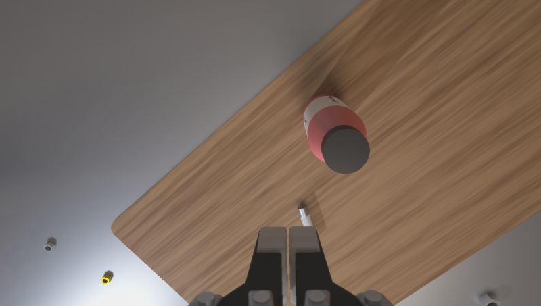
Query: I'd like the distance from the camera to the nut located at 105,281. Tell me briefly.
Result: Estimated at 16.4 inches.
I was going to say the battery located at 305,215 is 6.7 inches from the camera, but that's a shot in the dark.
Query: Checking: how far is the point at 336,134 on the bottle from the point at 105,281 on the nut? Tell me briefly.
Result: About 14 inches, straight-line.
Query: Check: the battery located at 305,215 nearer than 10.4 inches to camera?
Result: No
